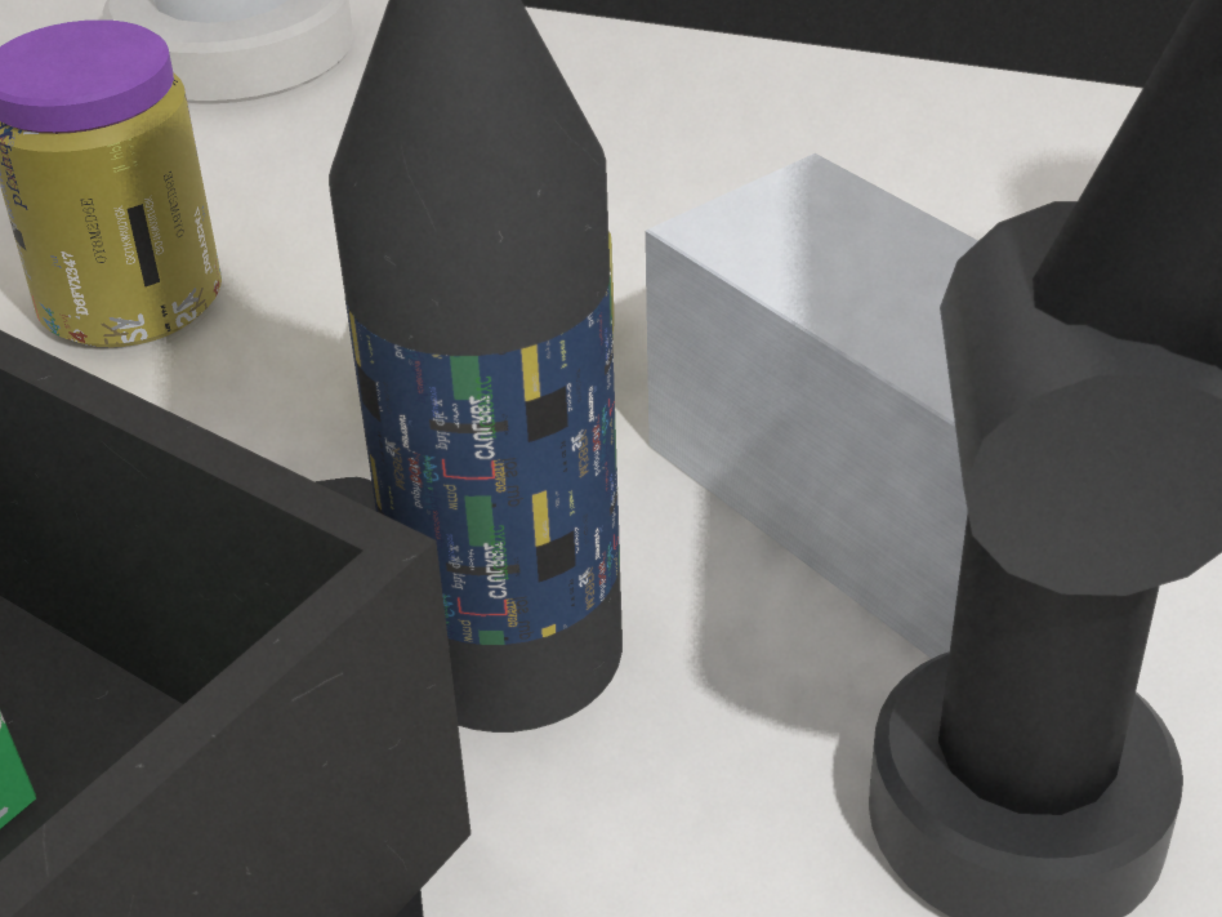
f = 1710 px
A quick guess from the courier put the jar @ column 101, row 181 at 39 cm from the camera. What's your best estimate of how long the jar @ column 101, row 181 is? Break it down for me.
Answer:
Distance ≈ 70.9 cm
Opposite edges: (60, 24), (149, 340)
Apparent span = √((149 − 60)² + (340 − 24)²) = 328 px
Actual span = distance × apparent span ÷ focal length = 70.9 × 328 ÷ 1710 = 13.6 cm
